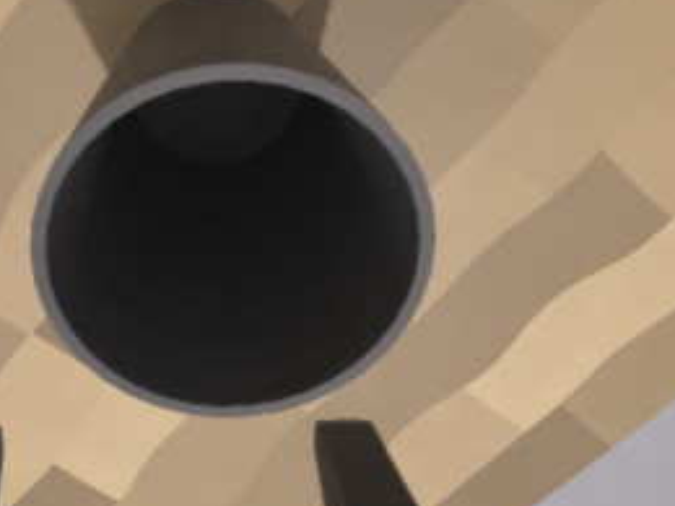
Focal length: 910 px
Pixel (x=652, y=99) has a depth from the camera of 298 mm.
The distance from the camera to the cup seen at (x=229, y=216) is 258 mm.
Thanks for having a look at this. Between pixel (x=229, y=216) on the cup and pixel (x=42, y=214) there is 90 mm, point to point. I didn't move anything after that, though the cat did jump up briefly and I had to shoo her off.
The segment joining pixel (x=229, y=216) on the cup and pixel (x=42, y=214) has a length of 90 mm.
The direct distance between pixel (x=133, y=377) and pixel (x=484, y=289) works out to 155 mm.
